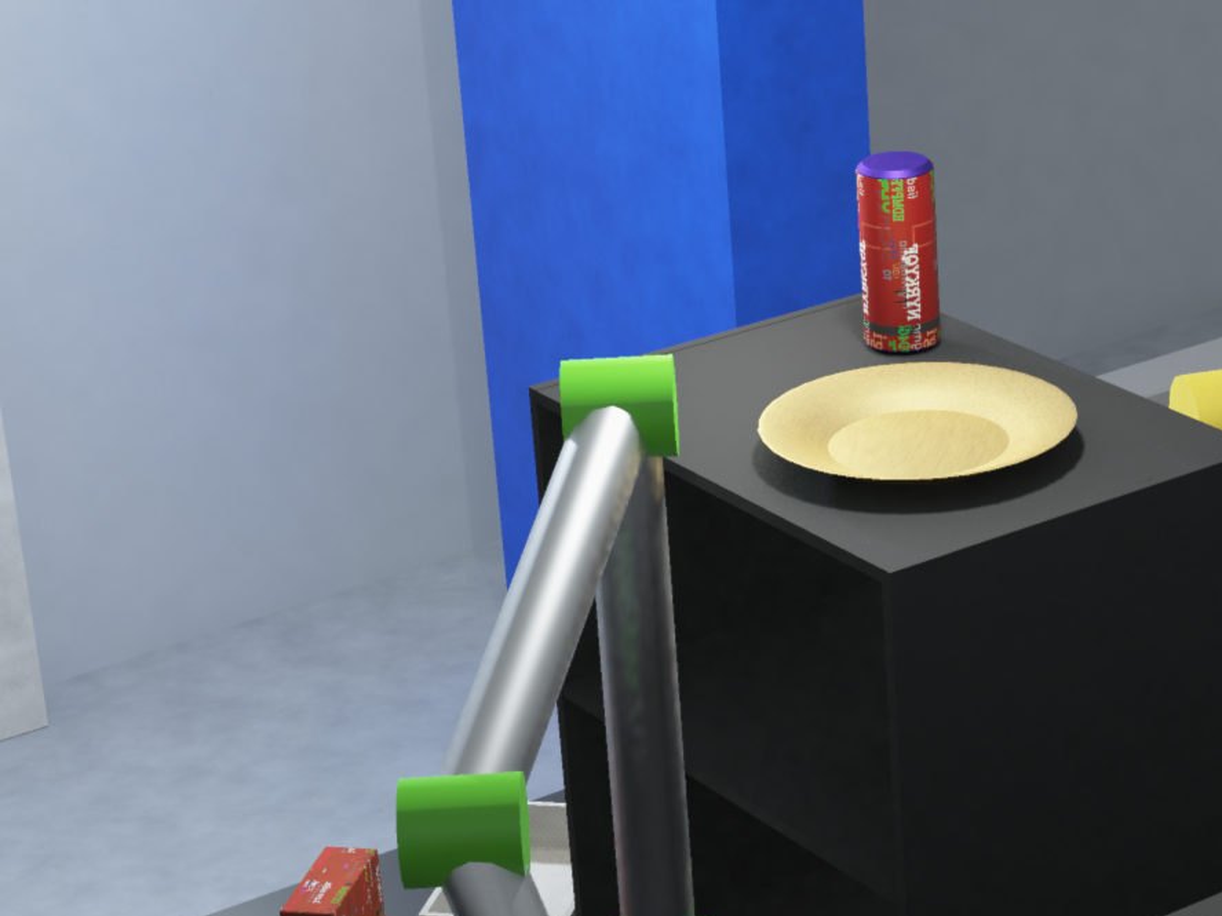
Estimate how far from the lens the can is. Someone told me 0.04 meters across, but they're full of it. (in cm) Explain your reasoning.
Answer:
Physical size ≈ 5.1 cm
Opposite edges: (861, 254), (935, 251)
Size in the image = √((935 - 861)² + (254 - 251)²) = 74 px
Focal length ≈ 3670 px
Distance = focal length × physical size / size in the image = 3670 × 5.1 / 74 = 252.9 cm
